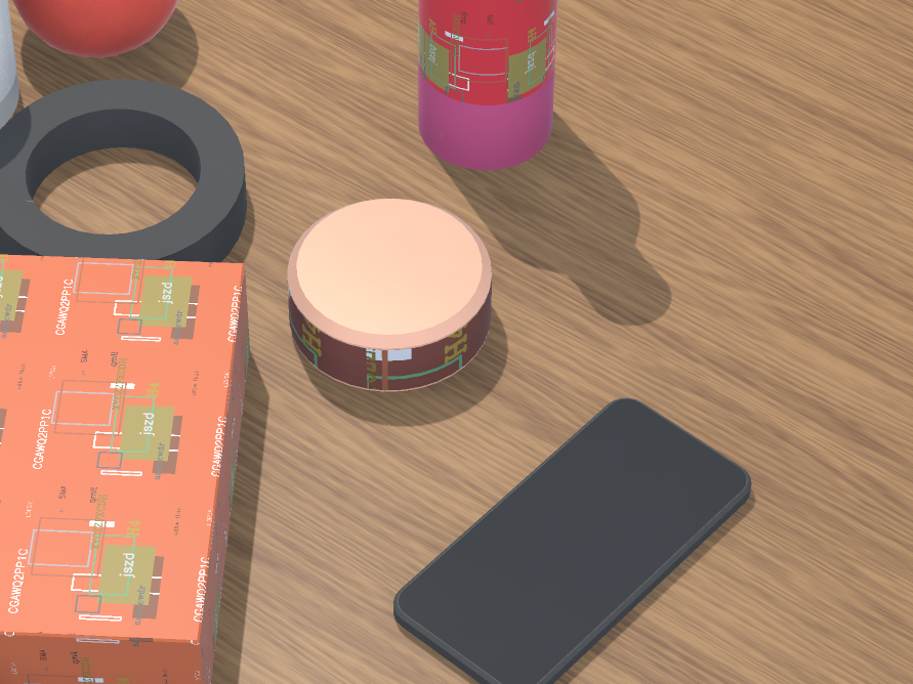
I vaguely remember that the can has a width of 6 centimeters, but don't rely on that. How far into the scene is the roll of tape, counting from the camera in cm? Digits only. 143
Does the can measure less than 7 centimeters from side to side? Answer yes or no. No.
